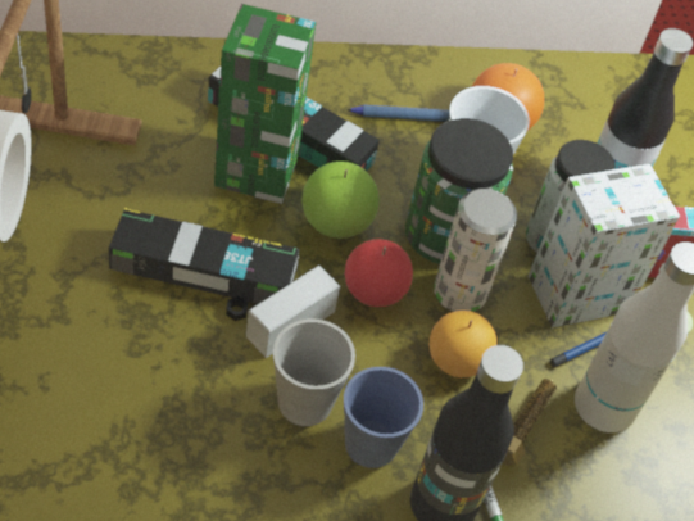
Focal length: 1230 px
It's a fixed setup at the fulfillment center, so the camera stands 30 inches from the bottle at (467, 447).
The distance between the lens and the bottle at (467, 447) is 30 inches.
